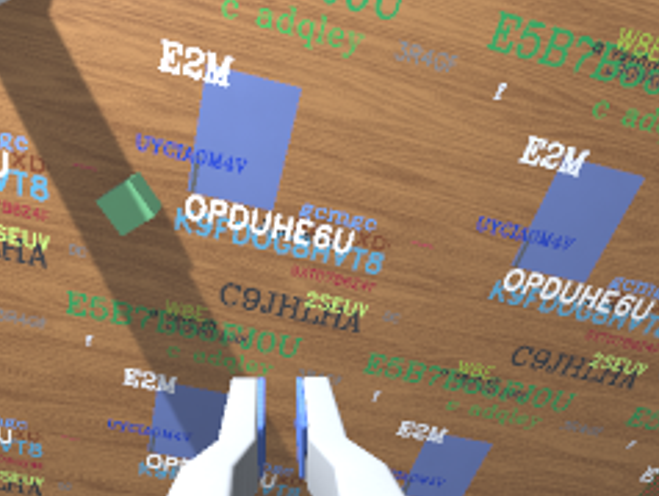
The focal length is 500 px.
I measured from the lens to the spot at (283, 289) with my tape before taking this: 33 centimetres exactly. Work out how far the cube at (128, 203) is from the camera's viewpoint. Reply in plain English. It's 27.6 centimetres away.
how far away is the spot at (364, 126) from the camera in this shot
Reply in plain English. 30.3 centimetres.
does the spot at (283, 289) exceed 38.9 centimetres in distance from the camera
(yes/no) No
